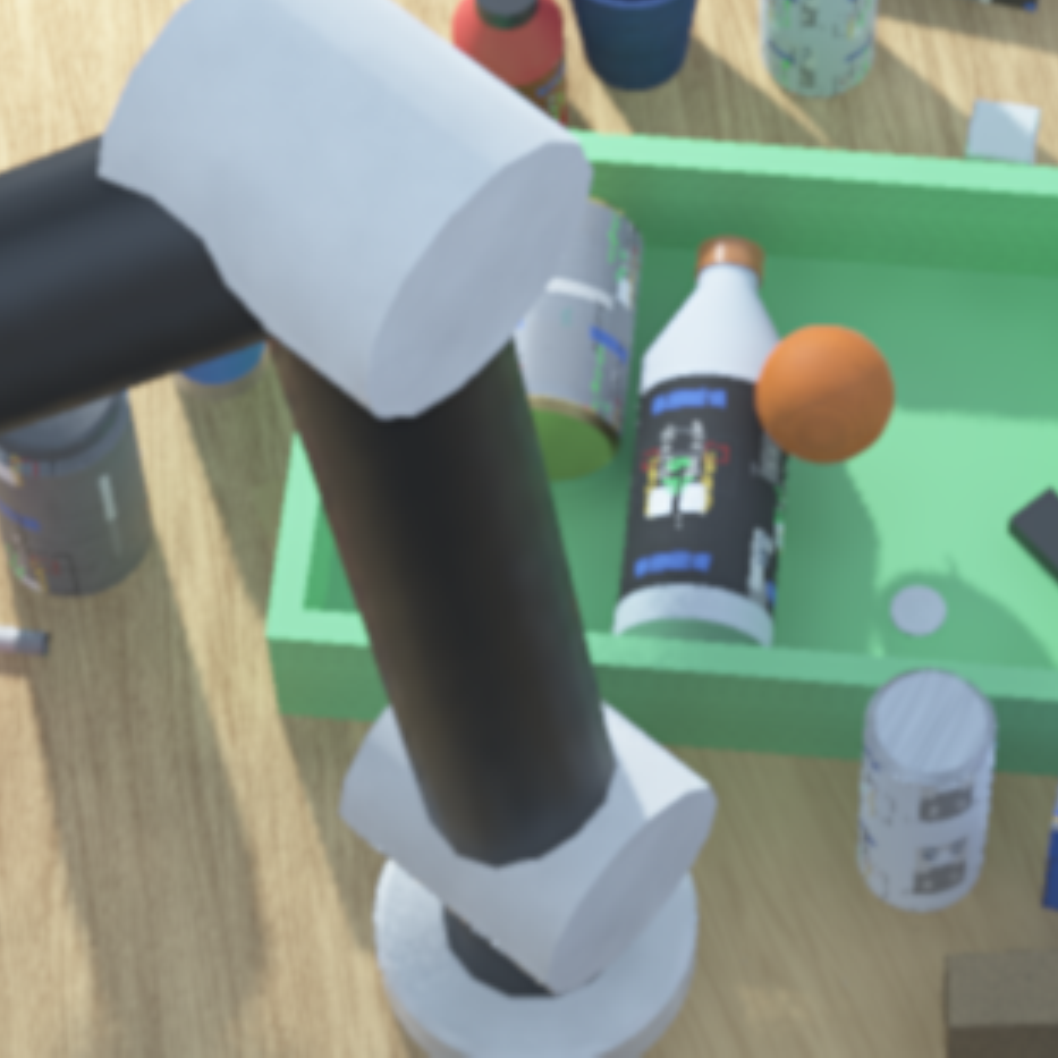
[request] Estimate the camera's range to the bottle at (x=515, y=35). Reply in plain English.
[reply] It's 2.38 m away.
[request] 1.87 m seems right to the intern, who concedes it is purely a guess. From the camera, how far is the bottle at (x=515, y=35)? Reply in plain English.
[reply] Its depth is about 2.38 m.
